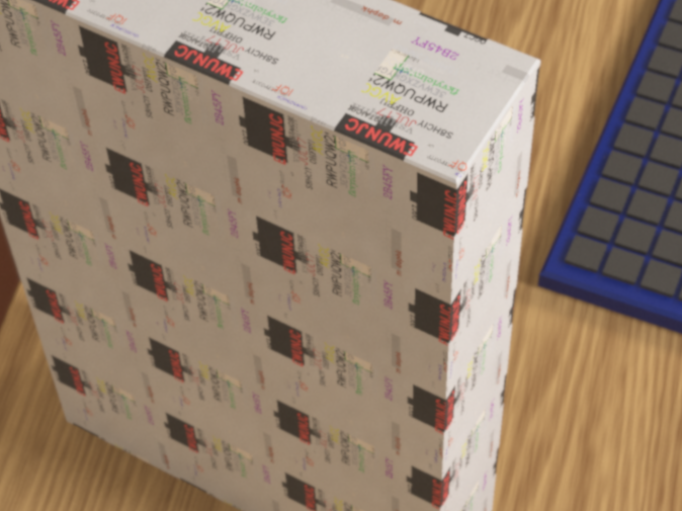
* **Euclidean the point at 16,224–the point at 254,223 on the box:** 13.5 cm
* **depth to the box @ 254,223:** 55 cm
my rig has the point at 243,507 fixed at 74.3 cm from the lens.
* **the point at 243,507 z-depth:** 74.3 cm
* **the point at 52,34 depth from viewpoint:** 52.8 cm
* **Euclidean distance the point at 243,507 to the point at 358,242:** 25.2 cm
